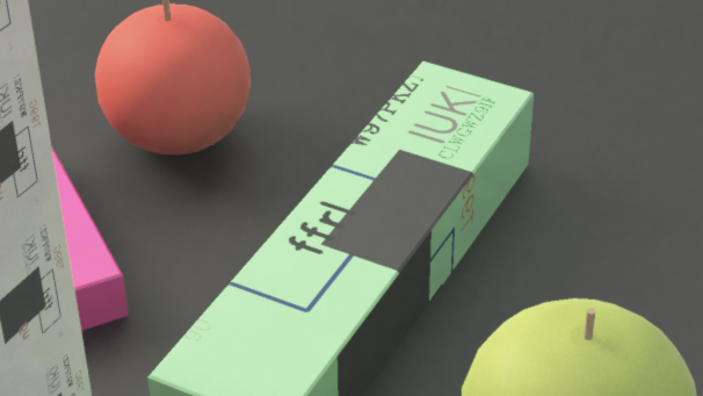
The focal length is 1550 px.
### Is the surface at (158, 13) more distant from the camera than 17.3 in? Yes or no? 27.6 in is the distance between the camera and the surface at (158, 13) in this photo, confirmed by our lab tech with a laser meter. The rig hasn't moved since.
Yes

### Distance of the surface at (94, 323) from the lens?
25 in

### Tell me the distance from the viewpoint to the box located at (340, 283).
23.4 in

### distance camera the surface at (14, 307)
20.1 in

